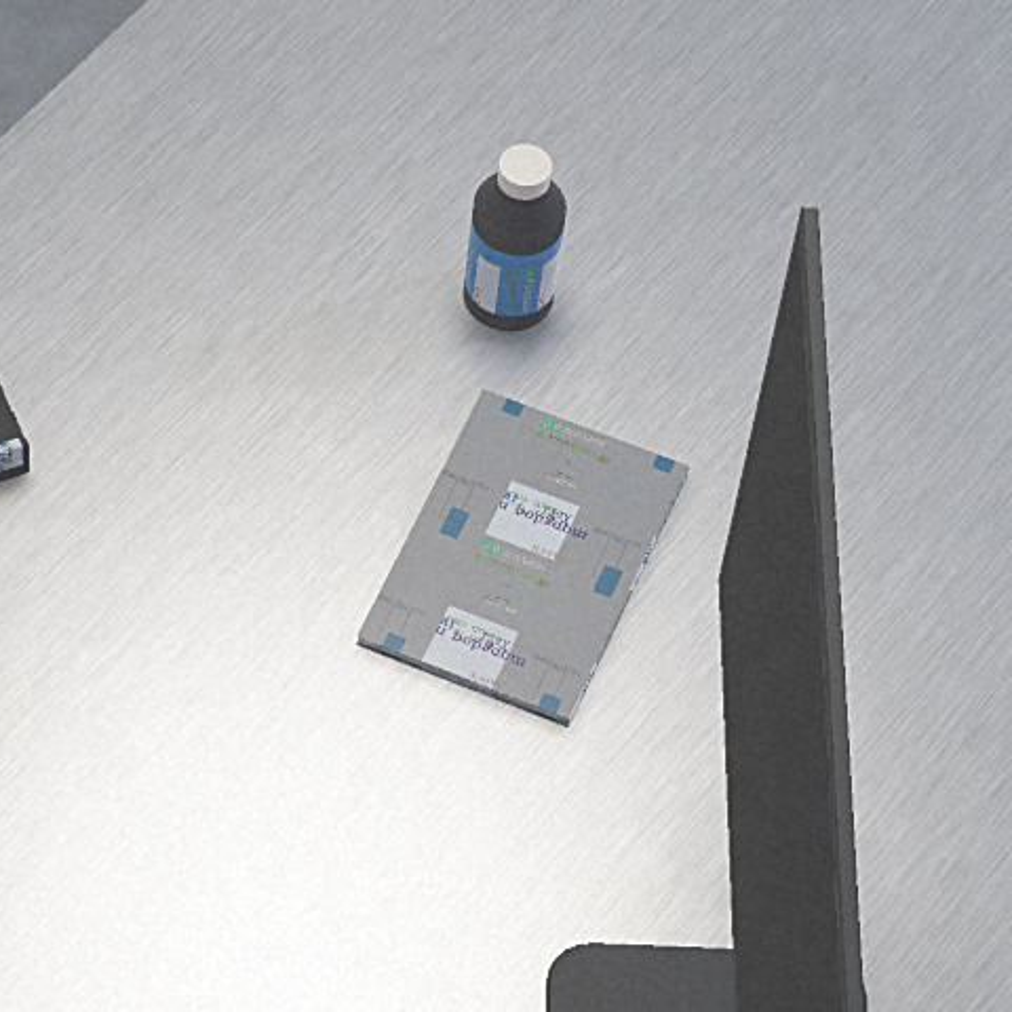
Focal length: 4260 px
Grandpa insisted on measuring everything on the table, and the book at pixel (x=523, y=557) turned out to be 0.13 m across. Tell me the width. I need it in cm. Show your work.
Physical span = 13.0 cm (given)
Answer: 13.0 cm
